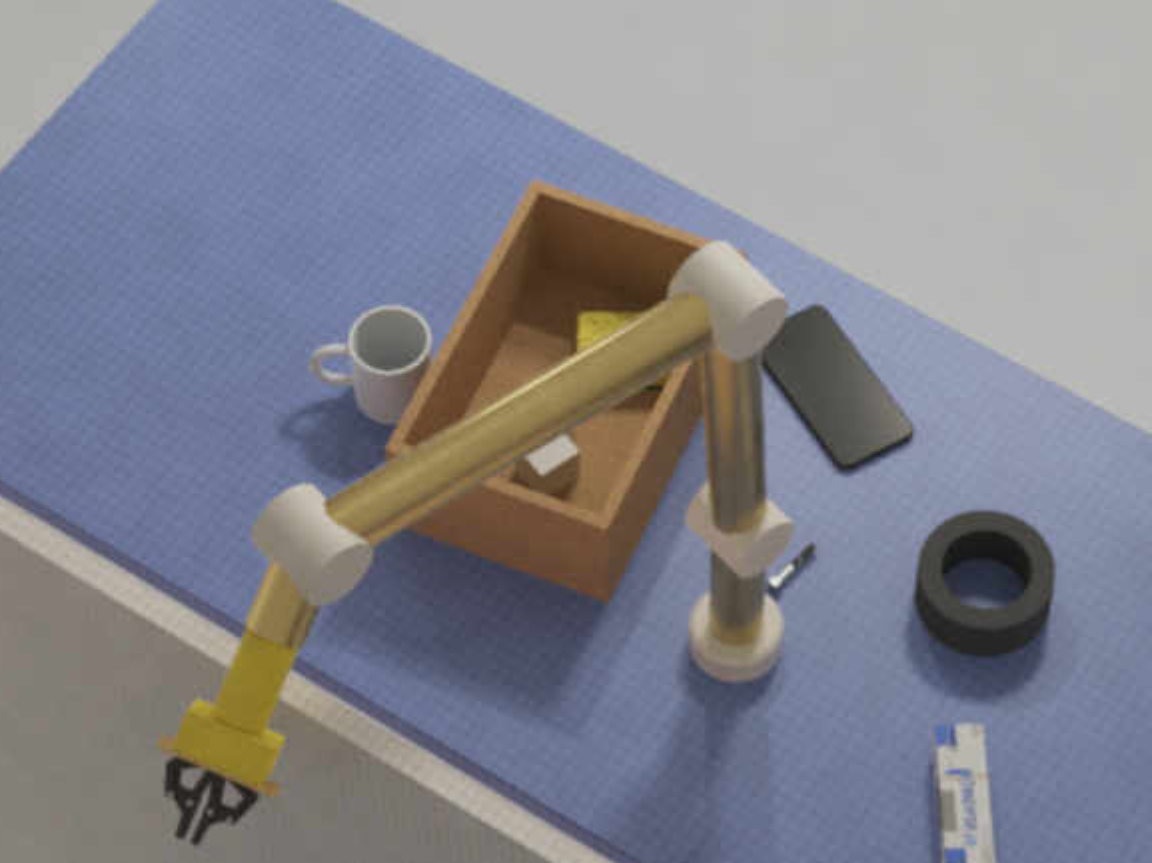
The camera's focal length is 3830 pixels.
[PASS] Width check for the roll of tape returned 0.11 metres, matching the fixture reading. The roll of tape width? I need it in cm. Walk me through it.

Actual size = 11.0 cm (from the question)
Answer: 11.0 cm
